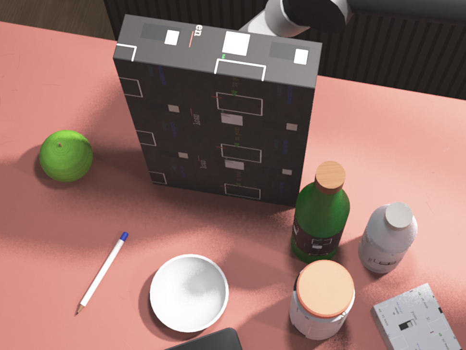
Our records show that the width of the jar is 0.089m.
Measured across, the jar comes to 0.089m.
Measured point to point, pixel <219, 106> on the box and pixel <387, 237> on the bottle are 0.337m apart.
